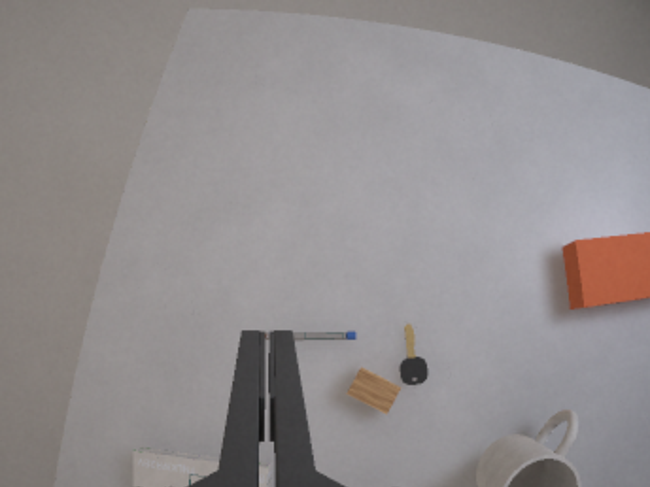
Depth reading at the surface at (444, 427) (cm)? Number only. 39.7
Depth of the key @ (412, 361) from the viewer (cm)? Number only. 40.9
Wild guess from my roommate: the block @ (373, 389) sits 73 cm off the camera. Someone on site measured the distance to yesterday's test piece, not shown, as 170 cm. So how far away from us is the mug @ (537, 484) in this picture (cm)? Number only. 37.3
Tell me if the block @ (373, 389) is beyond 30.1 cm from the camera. yes
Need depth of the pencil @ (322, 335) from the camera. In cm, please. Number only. 41.8
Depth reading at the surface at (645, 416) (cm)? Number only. 37.7
